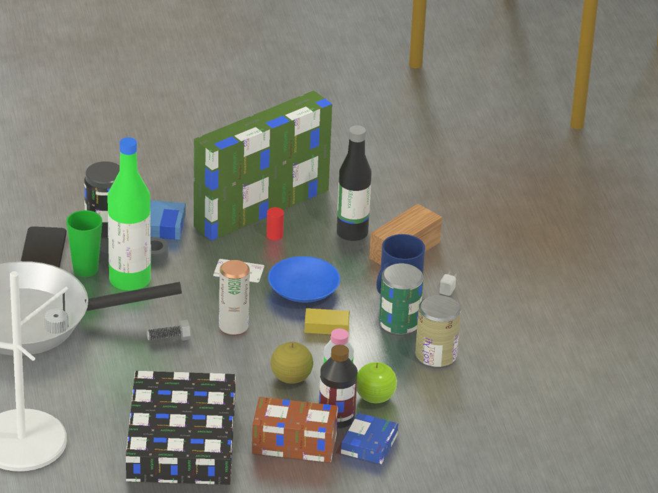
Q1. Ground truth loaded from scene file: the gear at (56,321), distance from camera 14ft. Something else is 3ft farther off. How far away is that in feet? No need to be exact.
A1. 17ft

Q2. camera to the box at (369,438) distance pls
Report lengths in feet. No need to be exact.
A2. 14ft

